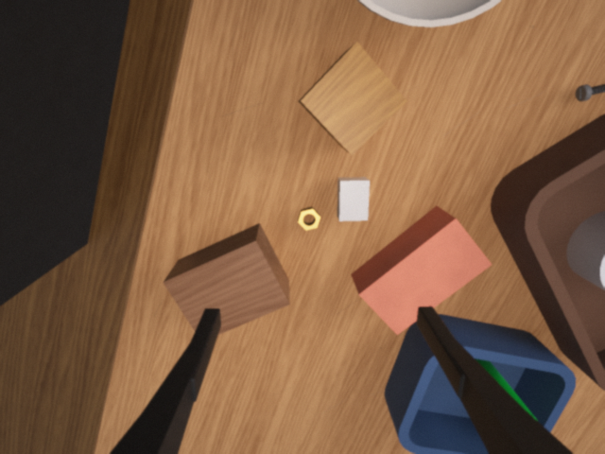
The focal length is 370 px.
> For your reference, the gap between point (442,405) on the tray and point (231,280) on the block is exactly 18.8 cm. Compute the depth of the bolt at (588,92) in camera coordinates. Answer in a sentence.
The depth is 19.9 cm.
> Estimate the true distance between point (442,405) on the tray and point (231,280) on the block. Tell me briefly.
Straight line: 18.8 cm.
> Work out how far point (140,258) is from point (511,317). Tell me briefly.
24.8 cm
